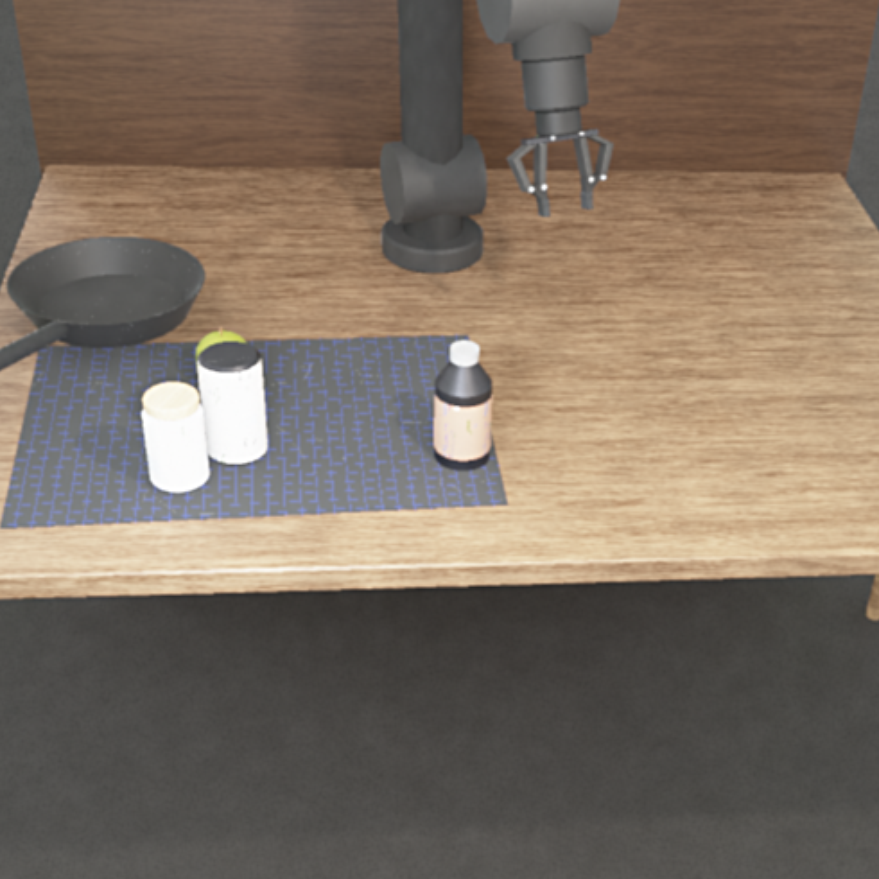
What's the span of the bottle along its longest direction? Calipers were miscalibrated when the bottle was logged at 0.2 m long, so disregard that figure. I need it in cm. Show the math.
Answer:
Distance ≈ 159.5 cm
Endpoints: (463, 341), (463, 470)
Size in the image = 470 - 341 = 129 px
Focal length ≈ 1470 px
Physical size = distance · size in the image / focal length = 159.5 · 129 / 1470 = 14.0 cm
